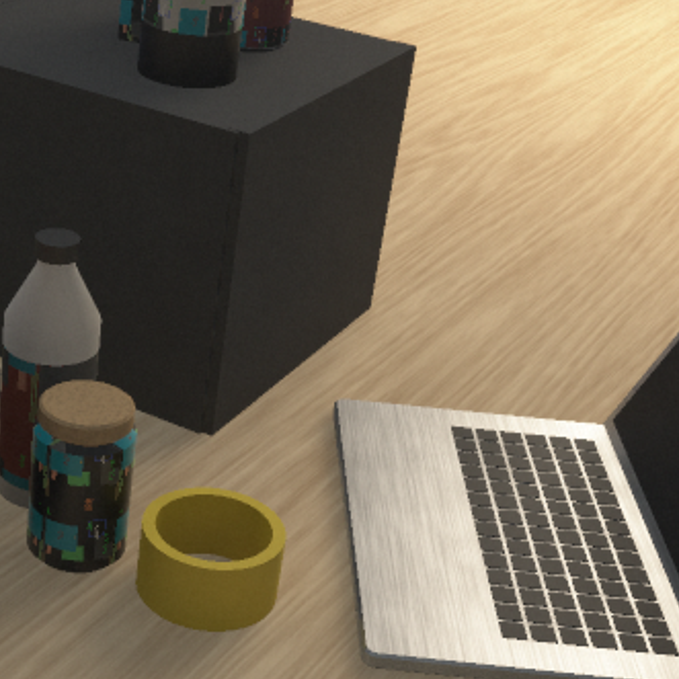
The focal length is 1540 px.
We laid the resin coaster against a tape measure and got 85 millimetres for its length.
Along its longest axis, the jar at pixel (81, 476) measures 125 millimetres.
